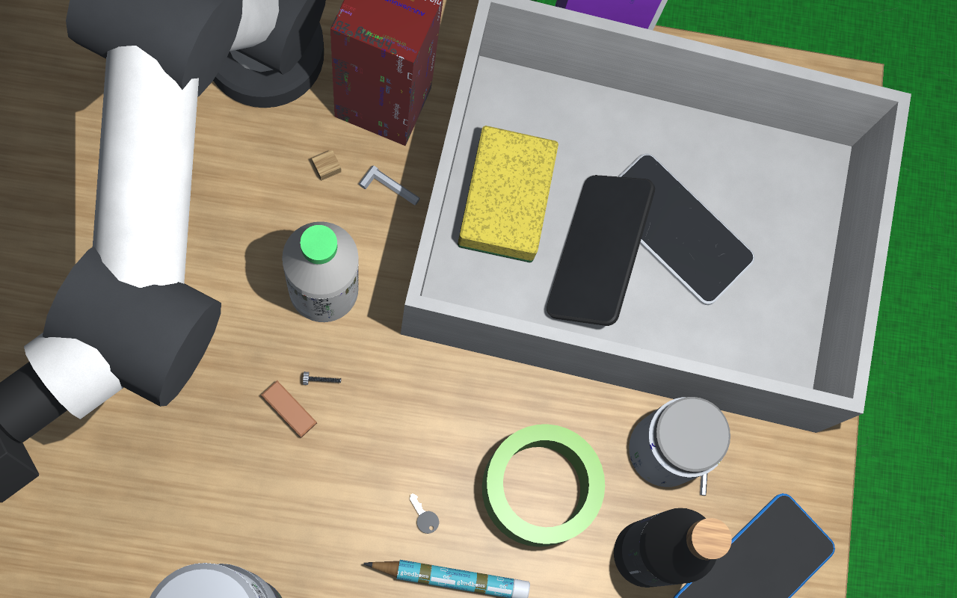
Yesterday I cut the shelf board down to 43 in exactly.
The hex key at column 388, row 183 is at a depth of 49 in.
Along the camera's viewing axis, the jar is 44 in out.
